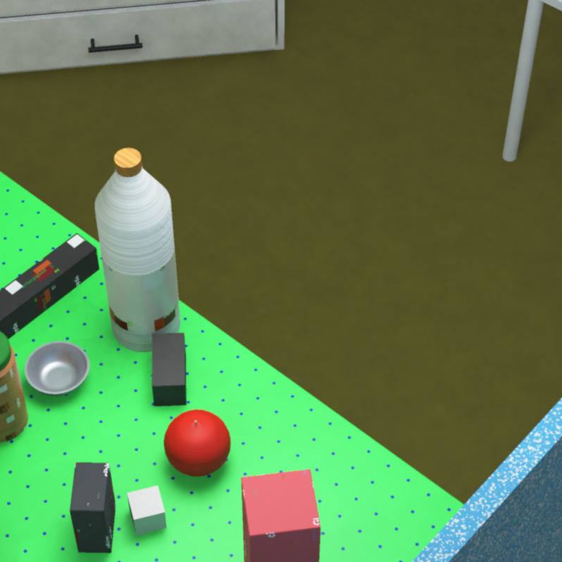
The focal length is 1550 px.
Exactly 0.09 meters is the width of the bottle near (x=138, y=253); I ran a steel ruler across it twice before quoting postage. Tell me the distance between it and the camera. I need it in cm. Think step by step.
True size = 9.0 cm (from the question)
Edge pixels: (101, 253), (173, 247)
Size in pixels = √((173 - 101)² + (253 - 247)²) = 72 px
Depth = focal length × true size / size in pixels = 1550 × 9.0 / 72 = 193.8 cm
